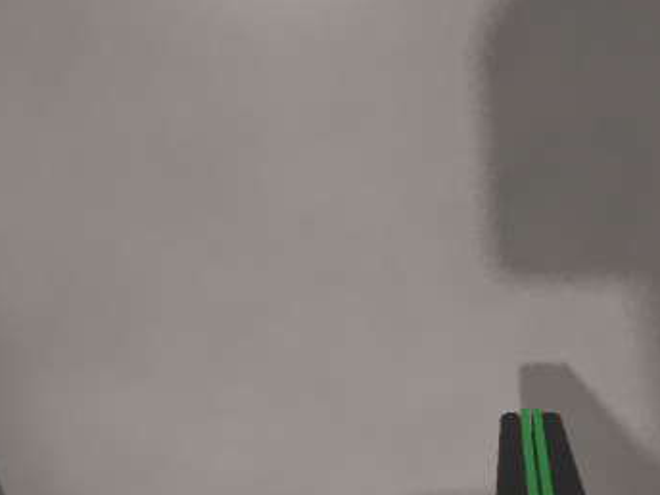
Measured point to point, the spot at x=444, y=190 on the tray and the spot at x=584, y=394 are 2.1 inches apart.
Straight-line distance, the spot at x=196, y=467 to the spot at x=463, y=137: 3.7 inches.
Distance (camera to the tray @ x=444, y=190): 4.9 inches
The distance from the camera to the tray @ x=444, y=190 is 4.9 inches.
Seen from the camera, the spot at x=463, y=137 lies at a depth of 4.8 inches.
